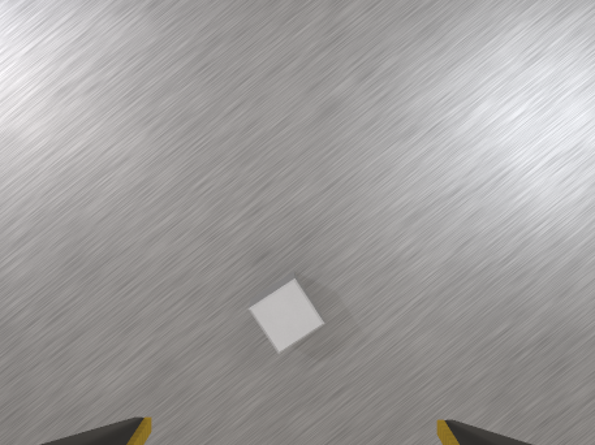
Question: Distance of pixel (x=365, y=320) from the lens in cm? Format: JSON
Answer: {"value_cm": 33.8}

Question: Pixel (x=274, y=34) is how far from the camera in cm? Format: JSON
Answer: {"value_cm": 32.8}

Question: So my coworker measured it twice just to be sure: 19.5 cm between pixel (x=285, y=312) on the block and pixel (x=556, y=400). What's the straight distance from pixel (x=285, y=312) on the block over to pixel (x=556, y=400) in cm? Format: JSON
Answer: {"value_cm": 19.5}

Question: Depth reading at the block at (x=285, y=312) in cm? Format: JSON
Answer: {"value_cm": 32.5}

